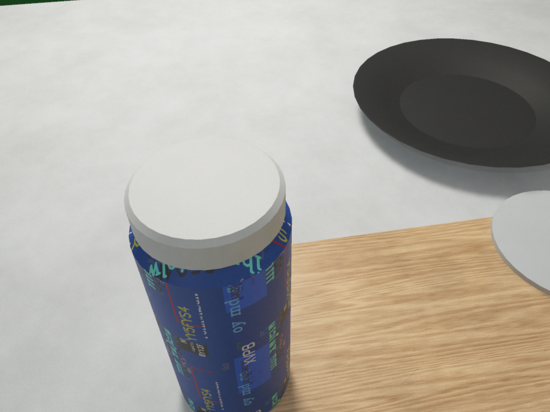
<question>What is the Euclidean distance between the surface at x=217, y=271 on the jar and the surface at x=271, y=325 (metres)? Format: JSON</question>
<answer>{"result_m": 0.046}</answer>
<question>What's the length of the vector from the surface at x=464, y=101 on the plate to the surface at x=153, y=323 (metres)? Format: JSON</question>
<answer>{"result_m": 0.35}</answer>
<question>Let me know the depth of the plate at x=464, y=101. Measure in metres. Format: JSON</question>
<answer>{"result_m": 0.457}</answer>
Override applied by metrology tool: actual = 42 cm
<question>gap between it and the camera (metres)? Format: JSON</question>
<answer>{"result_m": 0.42}</answer>
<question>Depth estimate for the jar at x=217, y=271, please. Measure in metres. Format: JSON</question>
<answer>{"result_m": 0.147}</answer>
